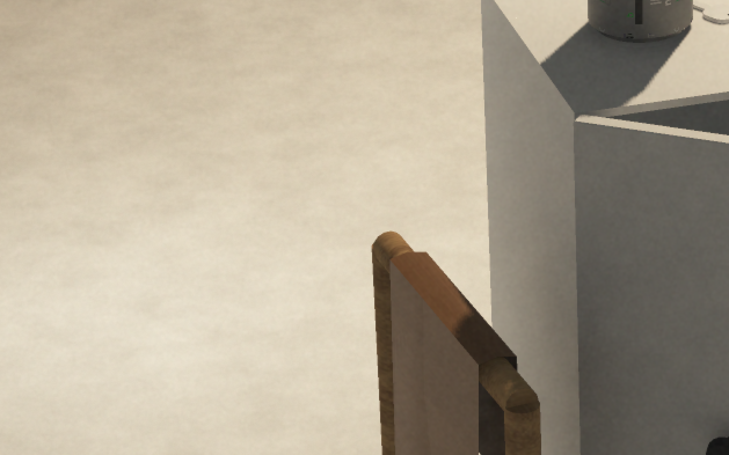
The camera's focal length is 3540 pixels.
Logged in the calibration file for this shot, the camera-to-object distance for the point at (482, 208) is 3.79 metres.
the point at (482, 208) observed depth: 3.79 metres
